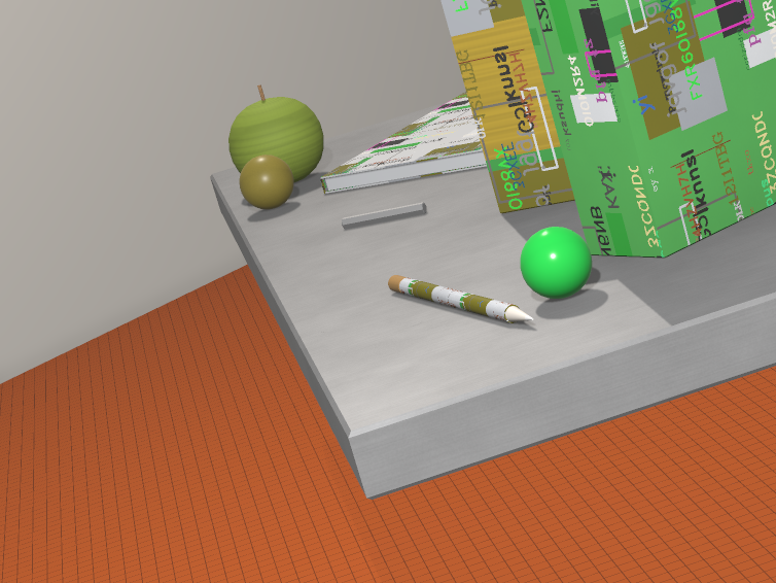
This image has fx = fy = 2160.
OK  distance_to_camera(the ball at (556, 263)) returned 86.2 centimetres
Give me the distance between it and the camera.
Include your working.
Distance from the camera = 86.2 cm (given)
There's nothing to calculate: the depth is 86.2 cm.
